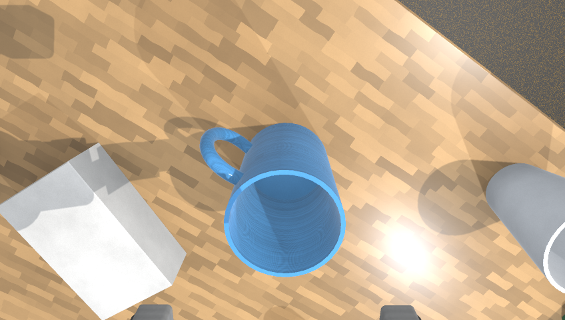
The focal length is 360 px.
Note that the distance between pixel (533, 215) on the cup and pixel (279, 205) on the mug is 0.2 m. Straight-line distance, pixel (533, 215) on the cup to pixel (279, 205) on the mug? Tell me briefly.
0.2 m, as you mentioned.

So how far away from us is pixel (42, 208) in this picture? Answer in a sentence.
It's 0.301 m away.

